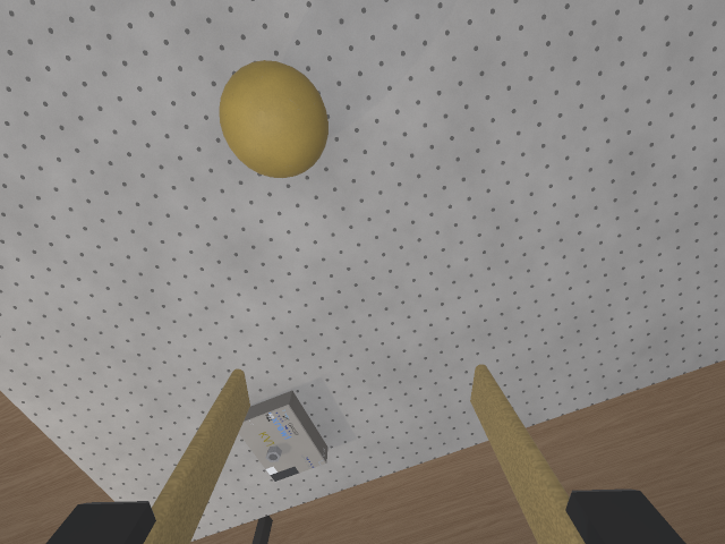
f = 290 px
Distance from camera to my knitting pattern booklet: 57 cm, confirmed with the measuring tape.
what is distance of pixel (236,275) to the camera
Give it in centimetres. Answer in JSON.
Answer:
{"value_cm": 25.6}
